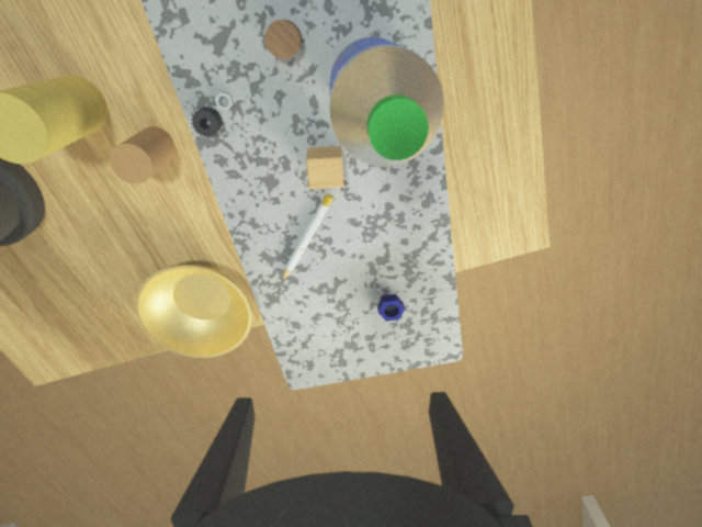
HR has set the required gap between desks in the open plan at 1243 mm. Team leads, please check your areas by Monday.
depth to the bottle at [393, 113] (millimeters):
210
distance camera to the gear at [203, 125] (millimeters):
364
